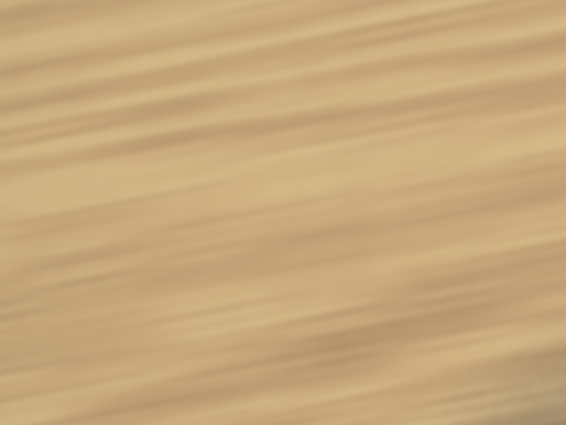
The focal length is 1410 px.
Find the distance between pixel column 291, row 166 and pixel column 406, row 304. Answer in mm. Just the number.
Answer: 29
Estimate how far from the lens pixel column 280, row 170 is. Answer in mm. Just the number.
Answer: 226
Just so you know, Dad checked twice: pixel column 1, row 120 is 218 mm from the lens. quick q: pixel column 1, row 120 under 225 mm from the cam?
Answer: Yes
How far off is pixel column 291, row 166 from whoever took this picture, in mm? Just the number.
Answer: 217
